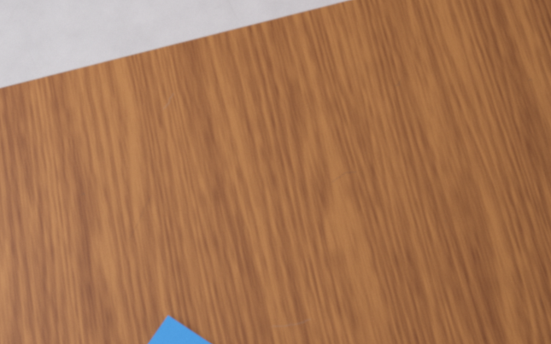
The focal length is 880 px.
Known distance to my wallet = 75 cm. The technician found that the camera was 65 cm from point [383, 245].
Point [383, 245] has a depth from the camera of 65 cm.
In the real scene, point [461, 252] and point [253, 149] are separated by 18 cm, point to point.
